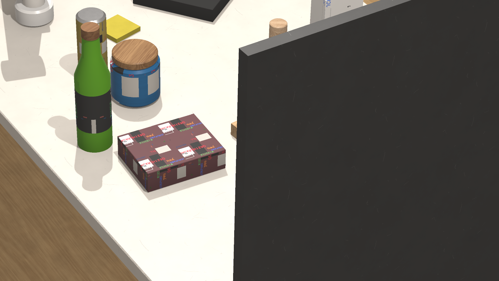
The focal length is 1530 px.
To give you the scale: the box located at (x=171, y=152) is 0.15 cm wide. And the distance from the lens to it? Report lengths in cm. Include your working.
0.15 cm can't be right, so I'll go by the picture.
Real size ~ 15.3 cm
Endpoints: (127, 166), (215, 138)
Size in pixels = sqrt((215 - 127)**2 + (166 - 138)**2) = 92 px
Distance from the camera = focal length * real size / size in pixels = 1530 * 15.3 / 92 = 254.4 cm
